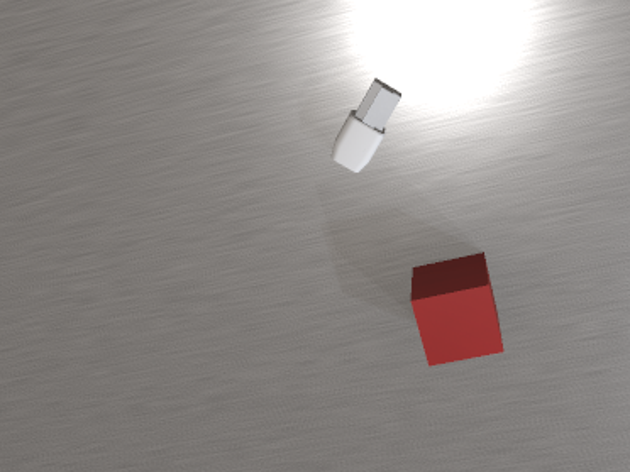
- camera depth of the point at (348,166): 296 mm
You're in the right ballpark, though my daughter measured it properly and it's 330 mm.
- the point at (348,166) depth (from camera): 330 mm
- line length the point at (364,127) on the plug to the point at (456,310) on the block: 87 mm
